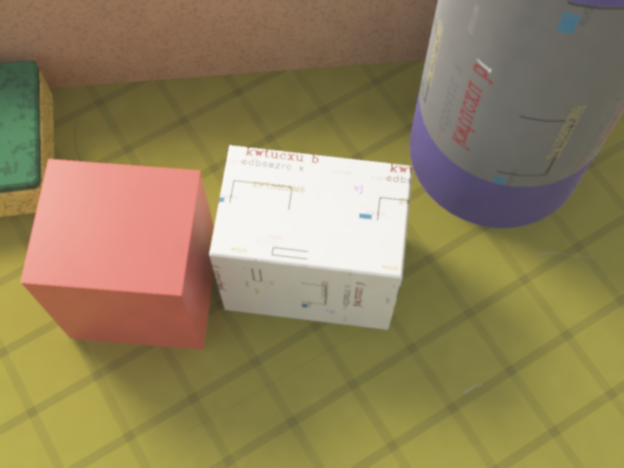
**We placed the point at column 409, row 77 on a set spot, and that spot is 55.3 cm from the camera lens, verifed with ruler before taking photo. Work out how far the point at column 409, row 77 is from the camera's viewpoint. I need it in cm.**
55.3 cm

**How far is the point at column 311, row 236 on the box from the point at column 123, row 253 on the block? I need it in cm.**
8.8 cm

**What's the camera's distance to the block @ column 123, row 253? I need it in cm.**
40.9 cm

